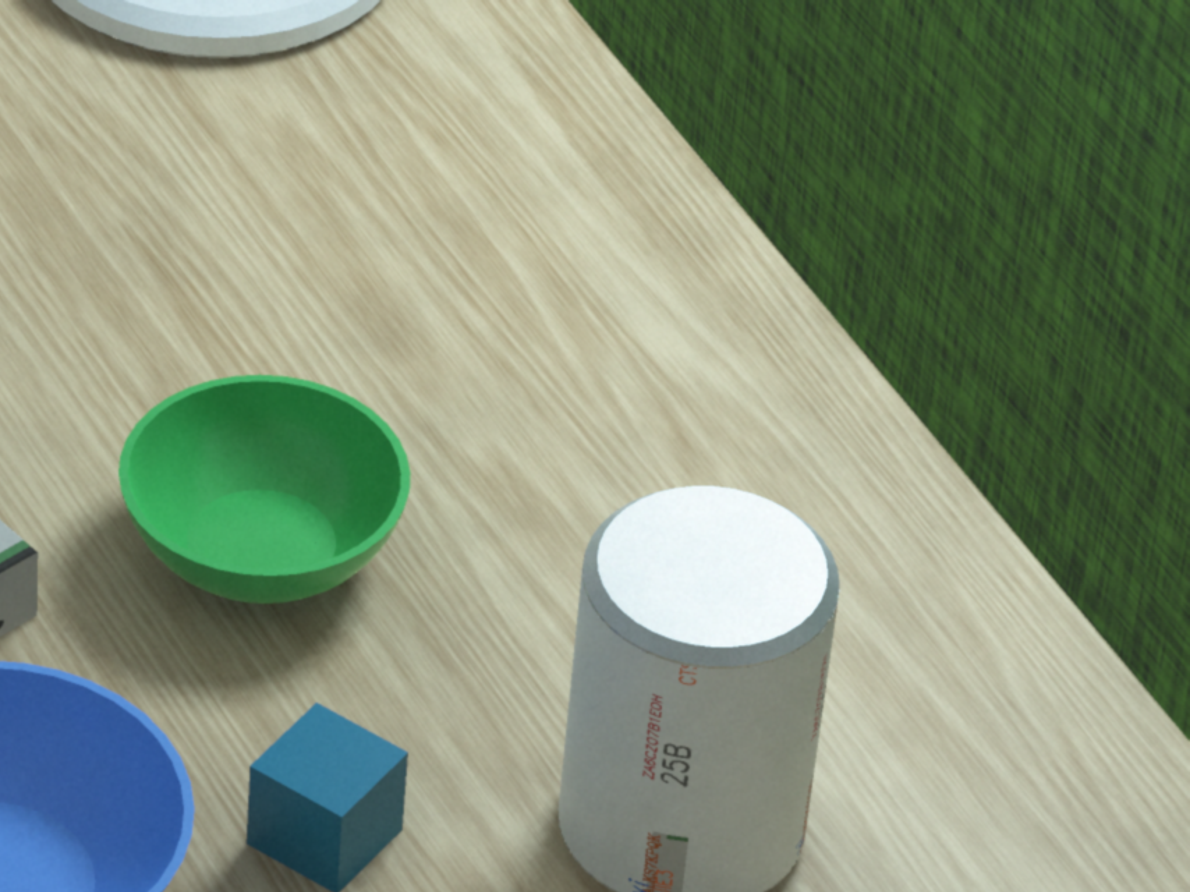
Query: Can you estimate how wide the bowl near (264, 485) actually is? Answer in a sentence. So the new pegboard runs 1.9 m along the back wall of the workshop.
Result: Width-wise, the bowl near (264, 485) comes in at 0.09 m.
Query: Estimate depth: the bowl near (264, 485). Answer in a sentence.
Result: Measured from the camera, the bowl near (264, 485) is 1.94 m away.
